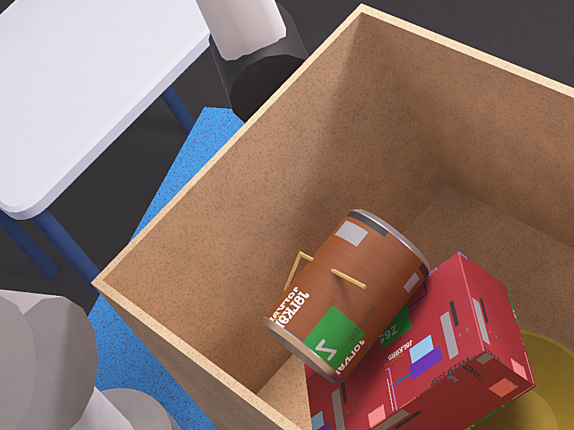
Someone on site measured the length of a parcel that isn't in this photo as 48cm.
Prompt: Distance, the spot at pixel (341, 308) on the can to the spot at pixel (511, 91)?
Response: About 19.5cm.

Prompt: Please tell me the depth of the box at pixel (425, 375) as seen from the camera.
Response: About 93.3cm.

